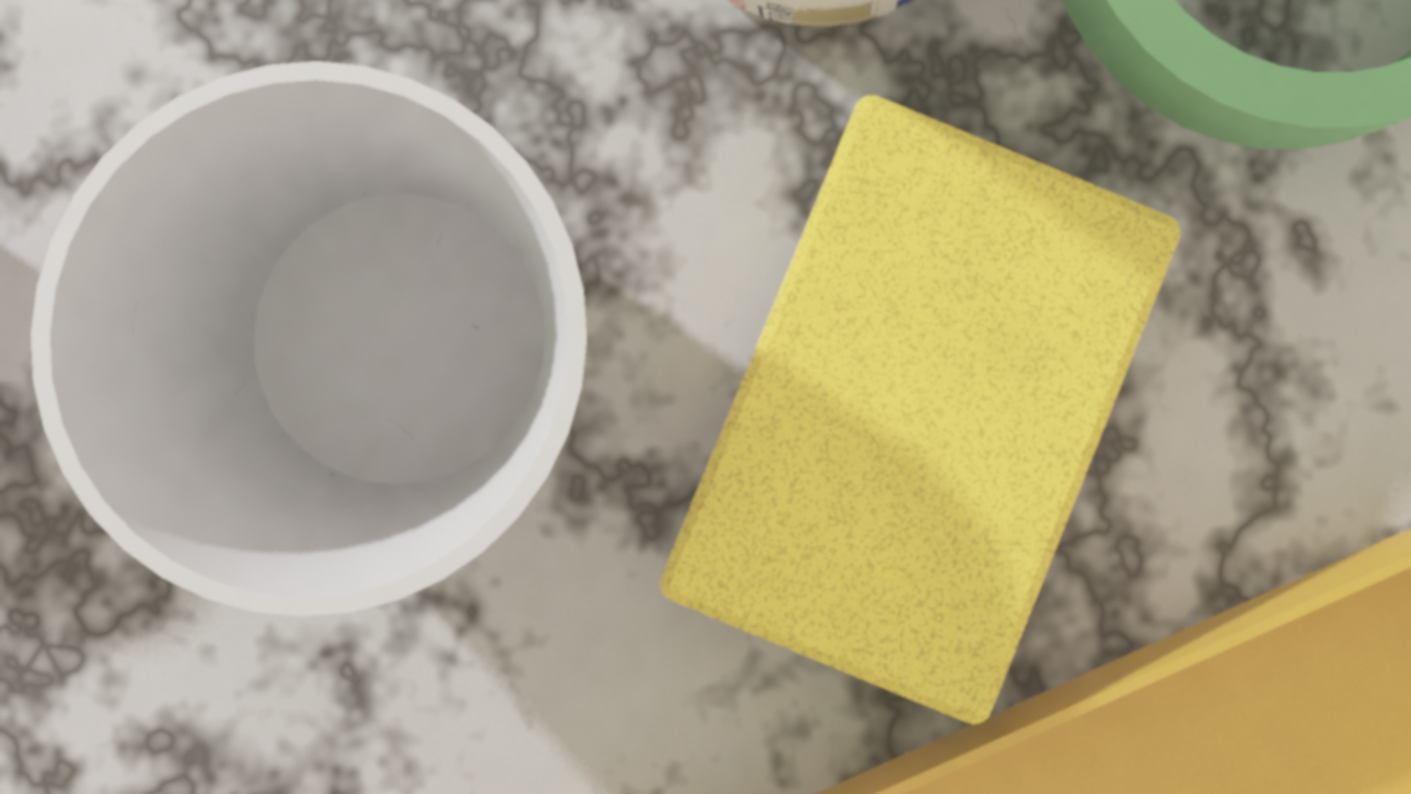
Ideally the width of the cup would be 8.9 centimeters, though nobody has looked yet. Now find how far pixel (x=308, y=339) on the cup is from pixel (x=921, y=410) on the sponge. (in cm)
12.5
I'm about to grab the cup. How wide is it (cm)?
9
